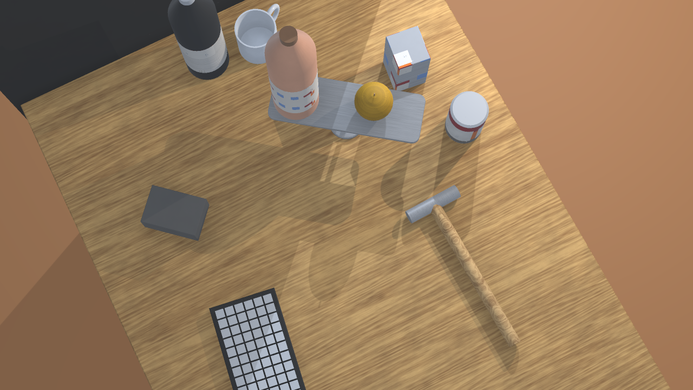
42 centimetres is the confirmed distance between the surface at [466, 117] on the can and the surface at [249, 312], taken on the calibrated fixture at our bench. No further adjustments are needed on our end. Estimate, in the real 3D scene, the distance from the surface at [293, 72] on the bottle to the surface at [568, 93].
112 centimetres

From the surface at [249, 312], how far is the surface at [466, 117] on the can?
42 centimetres

